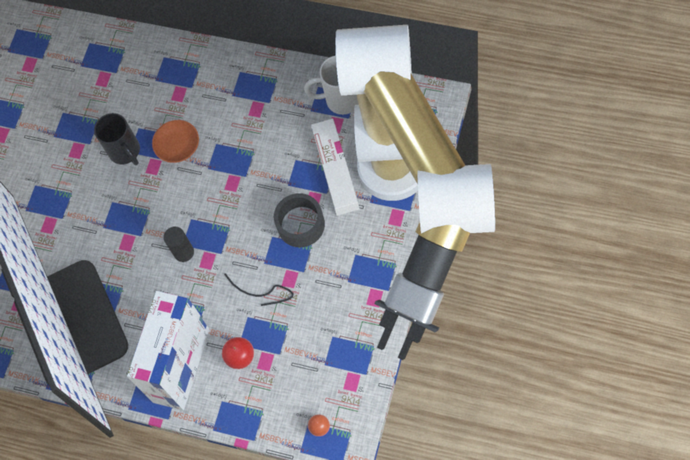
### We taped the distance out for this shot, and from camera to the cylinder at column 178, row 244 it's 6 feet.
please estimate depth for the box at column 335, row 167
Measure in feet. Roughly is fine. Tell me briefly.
6 feet.

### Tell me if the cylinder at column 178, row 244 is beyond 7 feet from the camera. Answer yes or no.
No

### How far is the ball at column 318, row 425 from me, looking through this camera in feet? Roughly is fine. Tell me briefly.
The camera is 6 feet from the ball at column 318, row 425.

